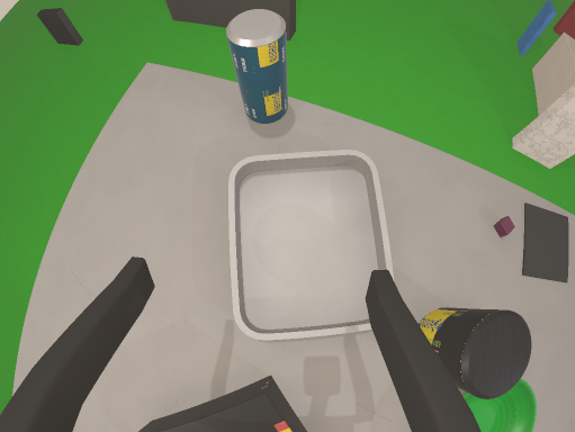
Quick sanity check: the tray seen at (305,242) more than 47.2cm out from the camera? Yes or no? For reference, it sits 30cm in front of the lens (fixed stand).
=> no
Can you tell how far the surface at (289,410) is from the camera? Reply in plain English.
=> It's 24.8cm away.
